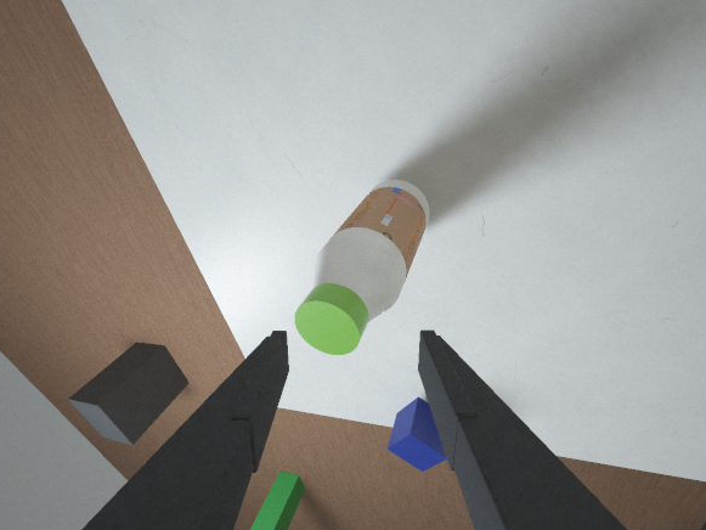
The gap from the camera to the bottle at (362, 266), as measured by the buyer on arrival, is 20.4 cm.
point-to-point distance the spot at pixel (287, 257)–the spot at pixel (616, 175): 31.4 cm
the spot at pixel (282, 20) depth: 27.3 cm
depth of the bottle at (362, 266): 20.4 cm
